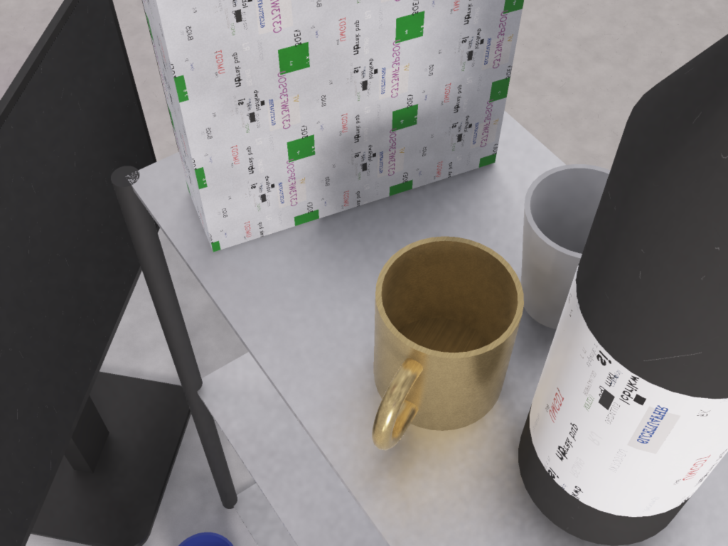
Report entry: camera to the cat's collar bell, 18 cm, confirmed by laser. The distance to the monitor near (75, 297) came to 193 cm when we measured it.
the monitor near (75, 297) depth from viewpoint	193 cm
